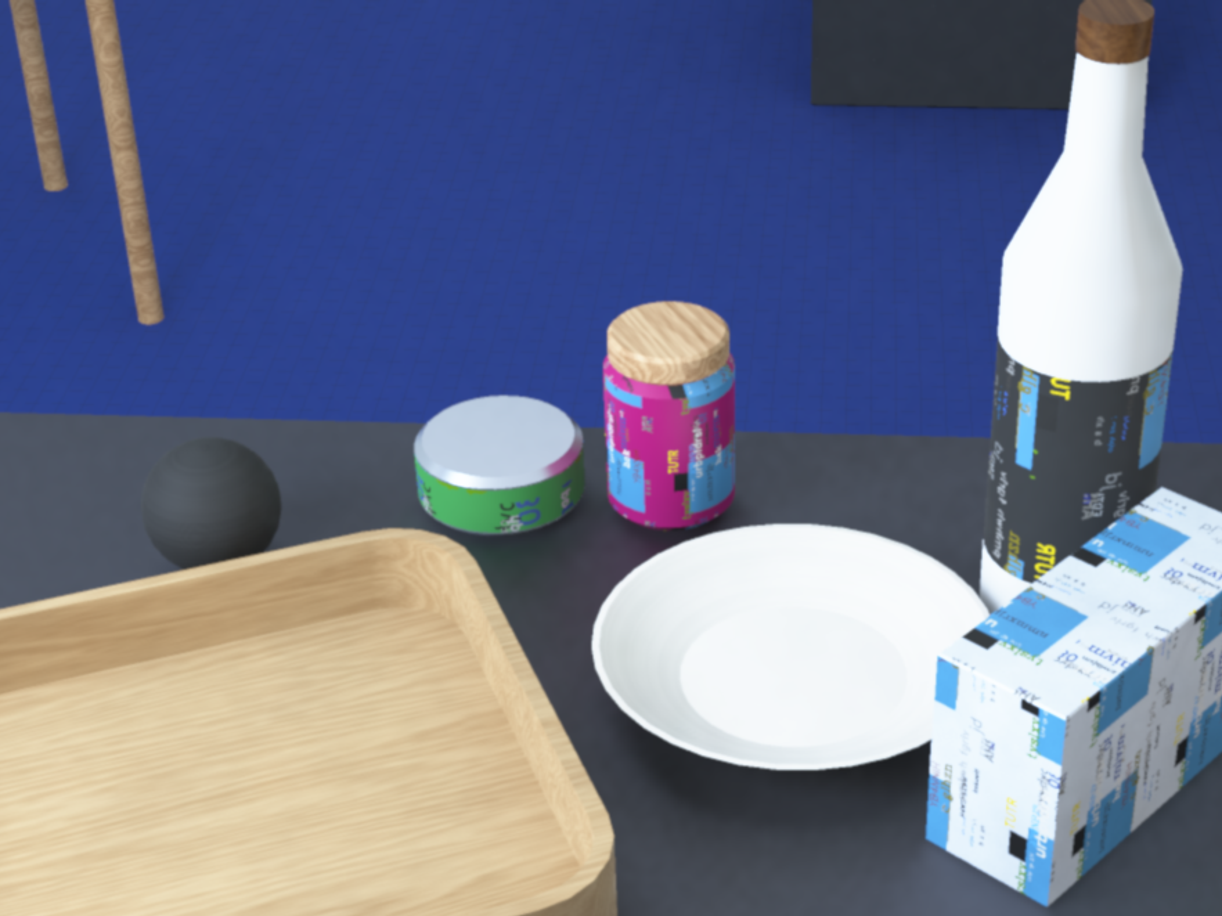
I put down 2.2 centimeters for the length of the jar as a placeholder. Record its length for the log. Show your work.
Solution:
Distance from the camera ≈ 116.7 cm
Endpoints: (669, 302), (669, 529)
Apparent span = 529 - 302 = 227 px
Focal length ≈ 2370 px
Physical span = distance from the camera × apparent span / focal length = 116.7 × 227 / 2370 = 11.2 cm
